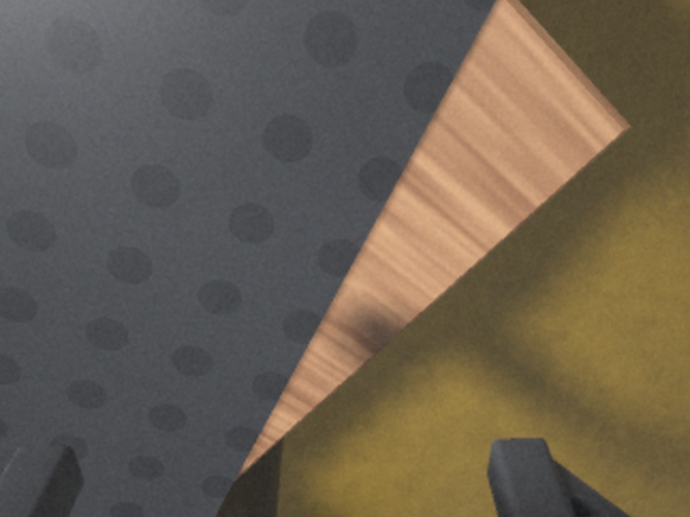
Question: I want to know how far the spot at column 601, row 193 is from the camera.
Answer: The range from the camera to the spot at column 601, row 193 is 110.6 cm.

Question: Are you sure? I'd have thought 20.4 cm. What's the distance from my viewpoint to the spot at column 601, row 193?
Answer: The spot at column 601, row 193 has a depth from the camera of 110.6 cm.

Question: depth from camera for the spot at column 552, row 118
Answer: The range from the camera to the spot at column 552, row 118 is 15 cm.

